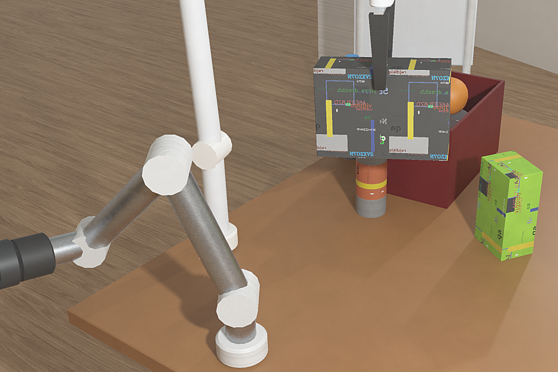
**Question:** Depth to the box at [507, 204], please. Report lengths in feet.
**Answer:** 4.7 feet

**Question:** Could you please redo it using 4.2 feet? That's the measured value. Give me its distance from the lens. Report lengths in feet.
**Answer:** 4.2 feet

